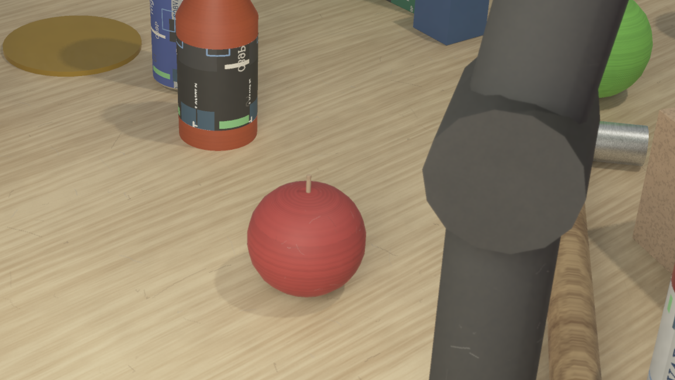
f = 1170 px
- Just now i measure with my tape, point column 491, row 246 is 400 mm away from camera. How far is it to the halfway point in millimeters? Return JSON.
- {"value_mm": 200}
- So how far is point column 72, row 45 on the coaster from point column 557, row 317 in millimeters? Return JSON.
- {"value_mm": 458}
